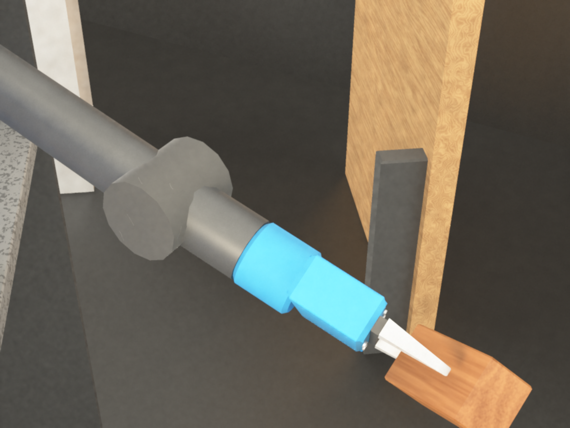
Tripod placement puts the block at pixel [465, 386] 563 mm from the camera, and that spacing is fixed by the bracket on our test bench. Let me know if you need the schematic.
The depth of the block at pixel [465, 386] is 563 mm.
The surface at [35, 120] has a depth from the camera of 659 mm.
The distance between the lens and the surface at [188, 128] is 3064 mm.
